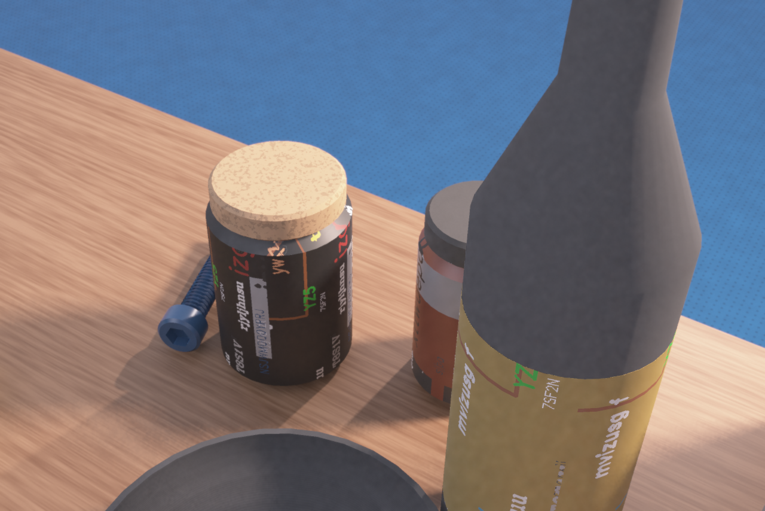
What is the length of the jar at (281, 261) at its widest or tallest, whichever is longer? I'd say 13 cm.
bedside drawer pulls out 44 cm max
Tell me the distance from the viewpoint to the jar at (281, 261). Around 44 cm.
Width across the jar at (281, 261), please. 7 cm wide.
